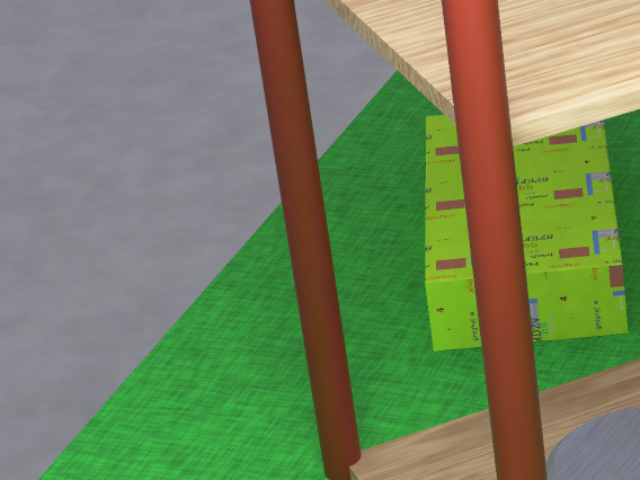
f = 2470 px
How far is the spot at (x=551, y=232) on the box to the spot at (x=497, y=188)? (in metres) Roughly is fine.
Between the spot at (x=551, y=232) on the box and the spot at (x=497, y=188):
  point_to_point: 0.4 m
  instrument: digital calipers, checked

0.4 m.

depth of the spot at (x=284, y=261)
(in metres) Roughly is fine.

1.3 m.

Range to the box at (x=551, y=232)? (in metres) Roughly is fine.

1.2 m.

